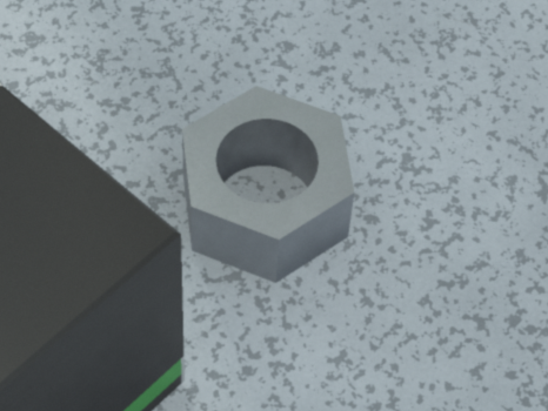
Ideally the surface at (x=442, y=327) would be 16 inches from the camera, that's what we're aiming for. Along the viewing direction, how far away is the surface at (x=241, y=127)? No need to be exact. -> Approx. 13 inches
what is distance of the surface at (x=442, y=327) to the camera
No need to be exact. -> Approx. 13 inches
